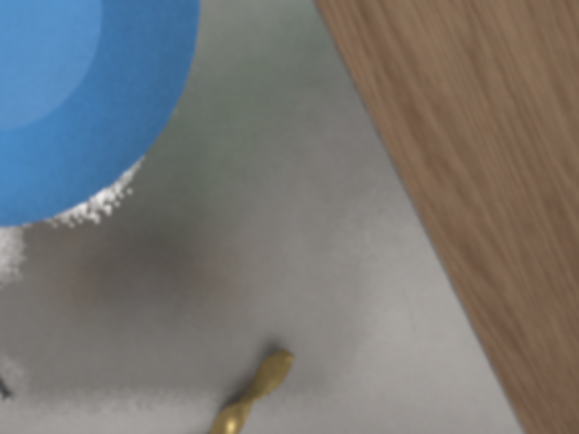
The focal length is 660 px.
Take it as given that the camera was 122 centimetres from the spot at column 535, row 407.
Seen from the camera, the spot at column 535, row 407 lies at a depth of 122 centimetres.
